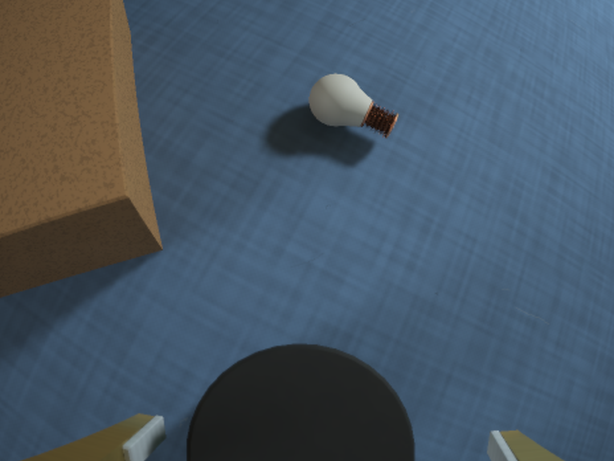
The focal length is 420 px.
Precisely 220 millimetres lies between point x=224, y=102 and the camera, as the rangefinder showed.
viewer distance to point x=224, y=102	220 millimetres.
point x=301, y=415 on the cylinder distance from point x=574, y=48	360 millimetres.
